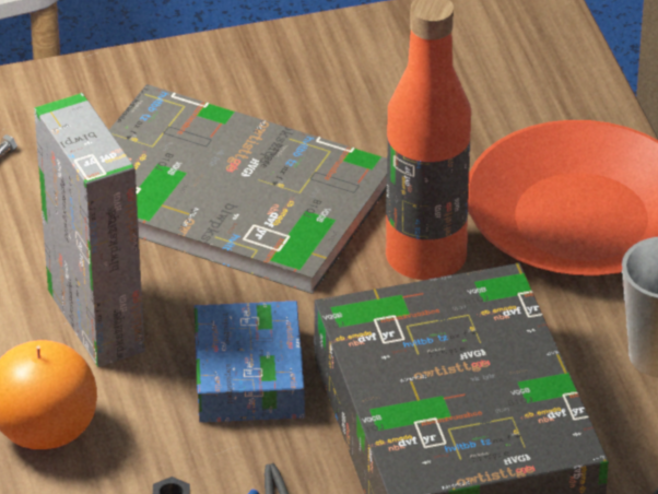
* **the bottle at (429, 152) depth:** 8 ft
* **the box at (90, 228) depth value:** 7.7 ft
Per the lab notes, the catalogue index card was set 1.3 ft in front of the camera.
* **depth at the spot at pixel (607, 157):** 8.6 ft
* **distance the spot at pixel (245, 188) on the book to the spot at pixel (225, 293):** 0.3 ft
